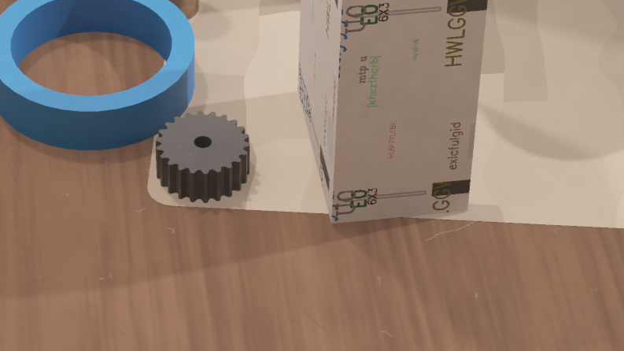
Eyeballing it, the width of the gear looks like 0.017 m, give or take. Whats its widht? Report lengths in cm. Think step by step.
Depth: about 113.3 cm
Edge pixels: (156, 157), (249, 157)
Apparent size = 249 - 156 = 93 px
Focal length: about 2510 px
Physical size = depth * apparent size / focal length = 113.3 * 93 / 2510 = 4.2 cm
